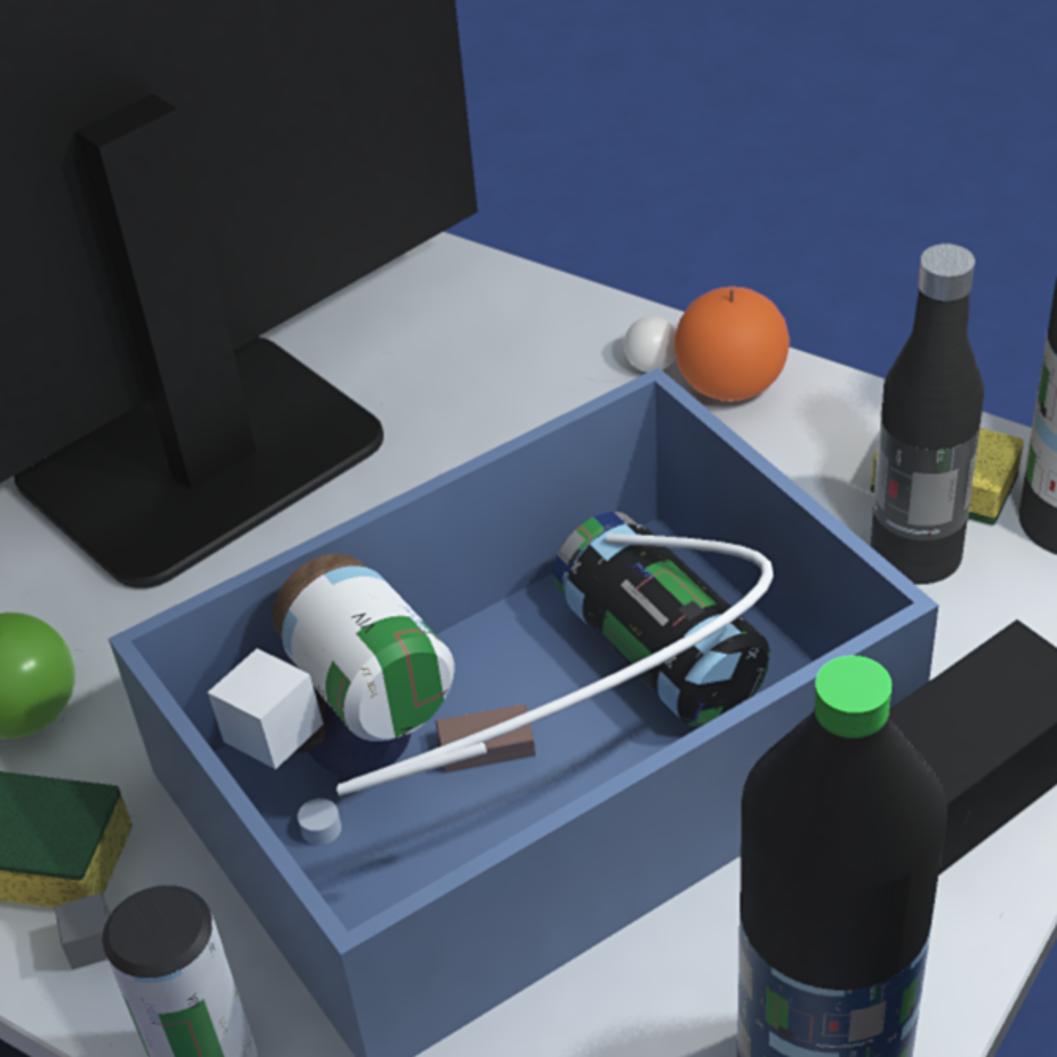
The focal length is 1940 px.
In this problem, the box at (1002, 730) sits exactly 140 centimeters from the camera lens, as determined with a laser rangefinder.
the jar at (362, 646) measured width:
8.8 centimeters
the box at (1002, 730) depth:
140 centimeters
